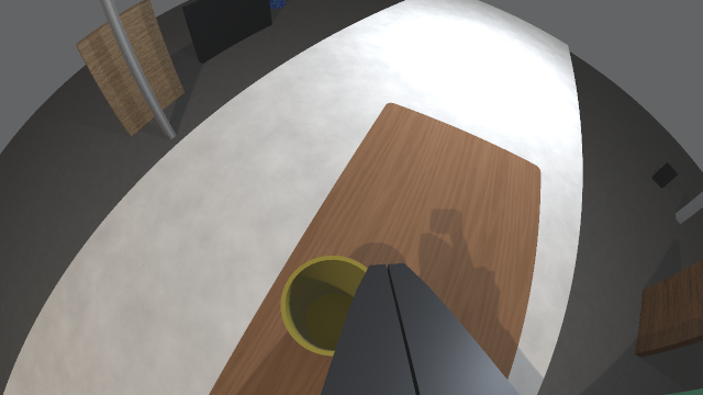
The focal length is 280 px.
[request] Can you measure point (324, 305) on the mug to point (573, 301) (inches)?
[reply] 56.4 inches.
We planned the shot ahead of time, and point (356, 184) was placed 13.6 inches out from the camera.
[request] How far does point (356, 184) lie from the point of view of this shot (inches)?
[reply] 13.6 inches.
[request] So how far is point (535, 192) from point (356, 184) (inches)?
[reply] 10.8 inches.
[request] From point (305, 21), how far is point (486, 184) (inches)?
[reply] 104.3 inches.
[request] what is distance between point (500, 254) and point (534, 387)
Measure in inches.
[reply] 6.9 inches.
